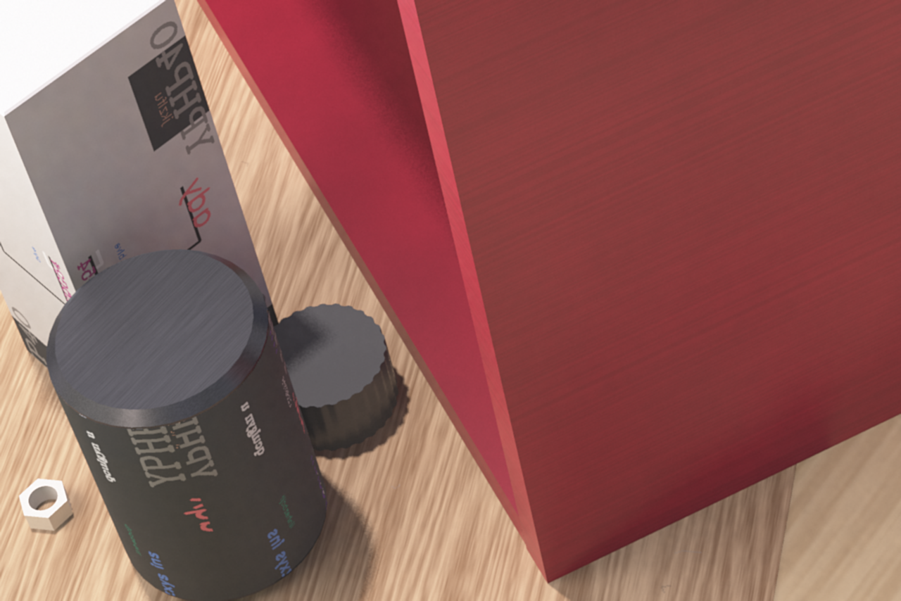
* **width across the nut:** 1.7cm
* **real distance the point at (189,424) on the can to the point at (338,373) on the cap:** 11.2cm
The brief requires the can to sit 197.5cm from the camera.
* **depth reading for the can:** 86cm
